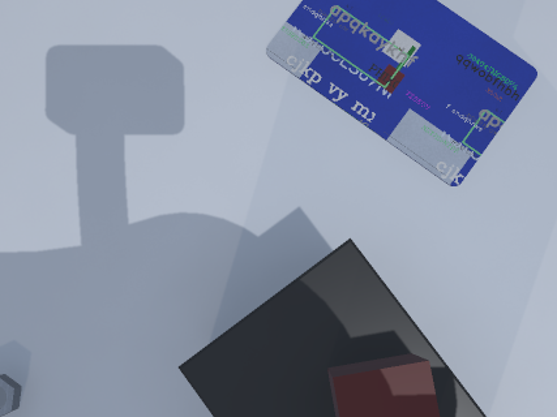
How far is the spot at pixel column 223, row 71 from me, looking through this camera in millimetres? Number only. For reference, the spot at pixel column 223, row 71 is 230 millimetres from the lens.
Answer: 230
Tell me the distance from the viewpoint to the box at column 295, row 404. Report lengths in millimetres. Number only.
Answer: 159
